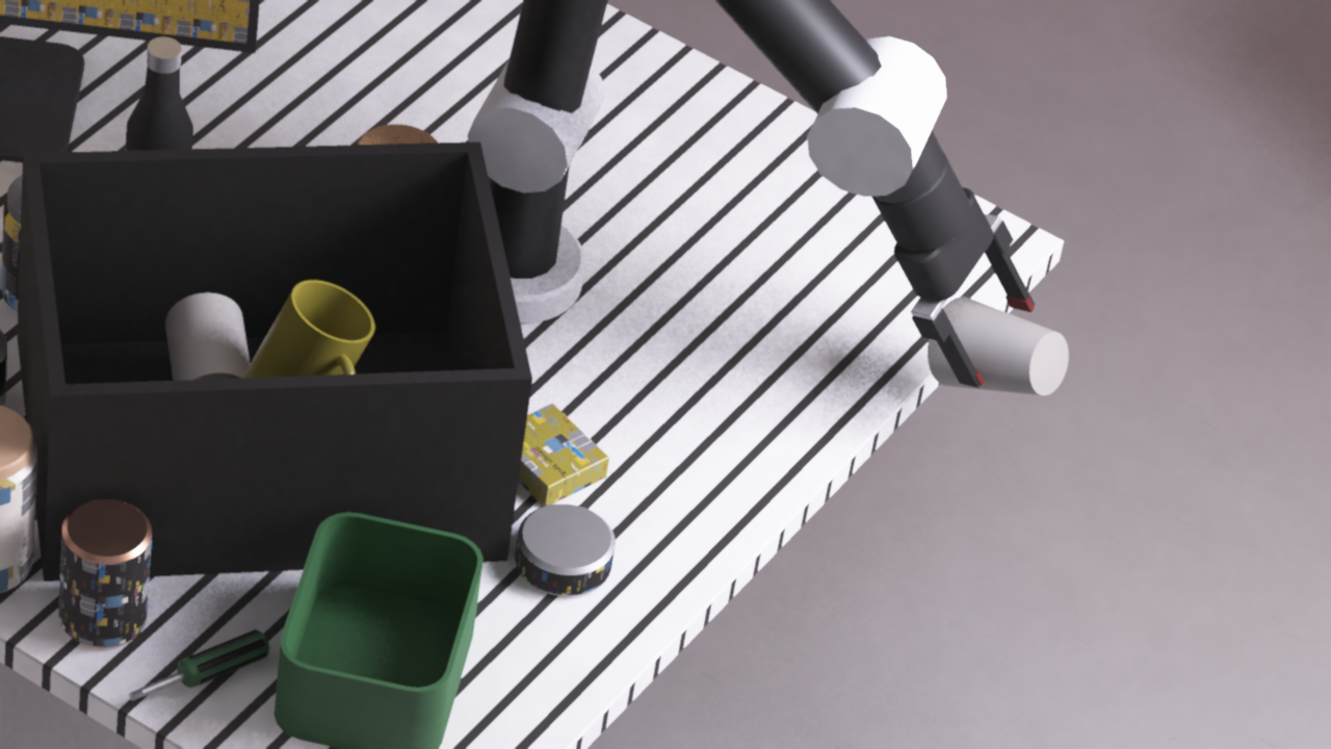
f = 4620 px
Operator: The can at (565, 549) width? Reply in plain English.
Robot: 0.08 metres
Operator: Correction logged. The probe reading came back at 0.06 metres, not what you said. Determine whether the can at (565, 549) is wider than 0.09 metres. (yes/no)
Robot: no
